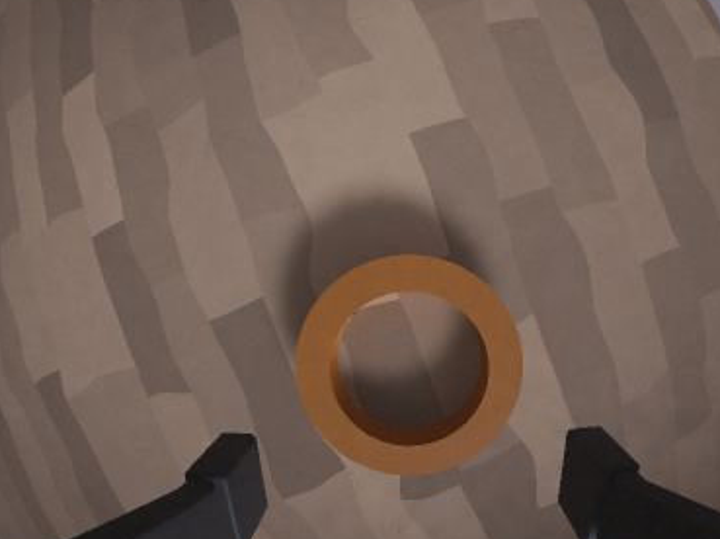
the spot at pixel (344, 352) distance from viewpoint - 22.4cm
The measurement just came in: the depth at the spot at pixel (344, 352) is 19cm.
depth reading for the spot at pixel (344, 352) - 19cm
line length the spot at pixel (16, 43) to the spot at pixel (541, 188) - 35.9cm
